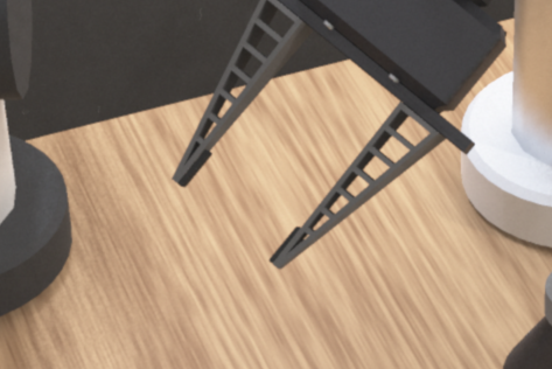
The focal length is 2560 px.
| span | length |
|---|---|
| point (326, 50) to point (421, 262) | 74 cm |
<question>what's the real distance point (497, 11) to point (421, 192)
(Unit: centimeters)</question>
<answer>Around 73.7 centimeters.</answer>
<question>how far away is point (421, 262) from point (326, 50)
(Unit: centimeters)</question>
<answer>74 centimeters.</answer>
